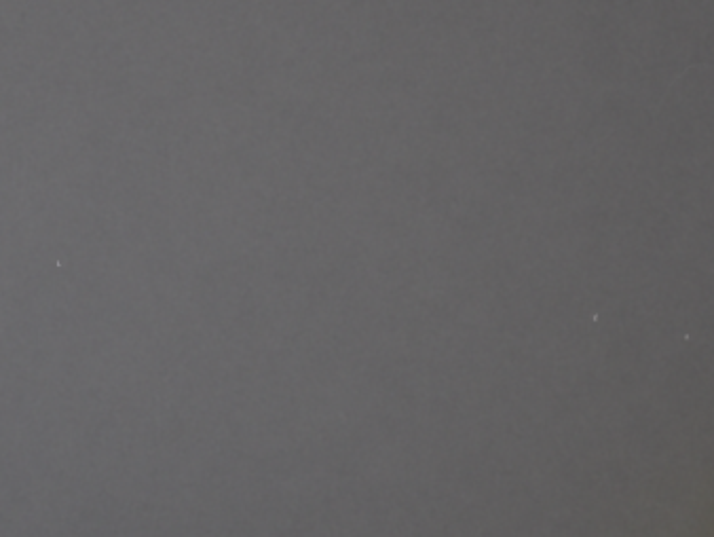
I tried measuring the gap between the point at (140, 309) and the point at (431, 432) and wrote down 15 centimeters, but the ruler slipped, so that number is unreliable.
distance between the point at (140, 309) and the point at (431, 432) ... 10 centimeters
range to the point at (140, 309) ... 28 centimeters
